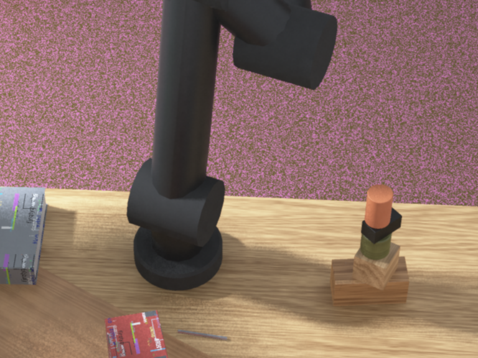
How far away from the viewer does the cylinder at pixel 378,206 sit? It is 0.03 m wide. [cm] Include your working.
Physical size ≈ 3.0 cm (your figure)
Endpoints: (366, 204), (391, 207)
Apparent size = √((391 - 366)² + (207 - 204)²) = 25 px
Focal length ≈ 1420 px
Distance from the camera = focal length × physical size / apparent size = 1420 × 3.0 / 25 = 170.4 cm
